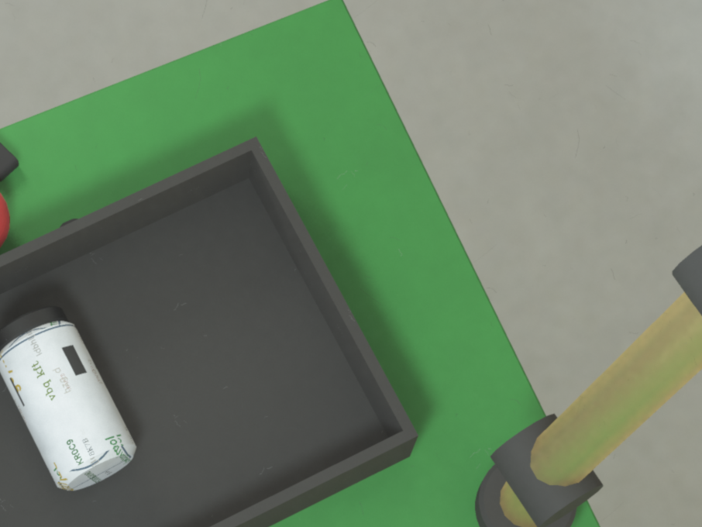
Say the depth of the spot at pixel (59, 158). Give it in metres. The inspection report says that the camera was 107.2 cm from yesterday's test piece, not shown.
about 2.27 metres
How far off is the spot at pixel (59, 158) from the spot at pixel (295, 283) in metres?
about 0.24 metres
